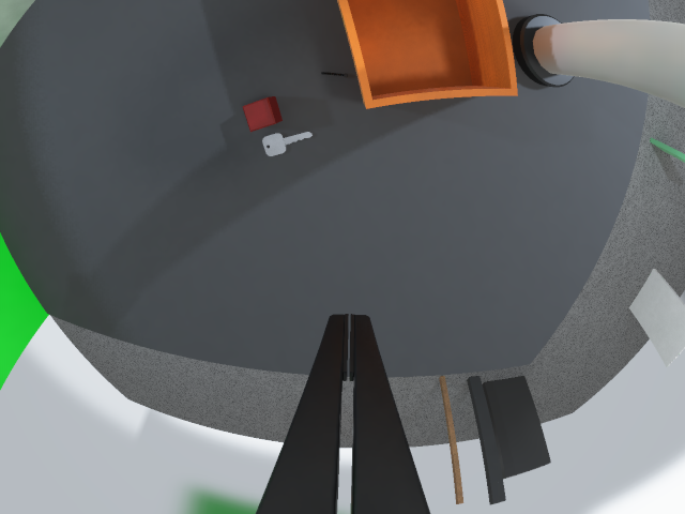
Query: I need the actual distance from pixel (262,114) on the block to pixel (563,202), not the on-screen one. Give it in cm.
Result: 41 cm
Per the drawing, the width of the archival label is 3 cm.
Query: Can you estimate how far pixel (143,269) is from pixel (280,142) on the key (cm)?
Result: 36.5 cm
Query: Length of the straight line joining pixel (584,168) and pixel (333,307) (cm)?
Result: 45 cm
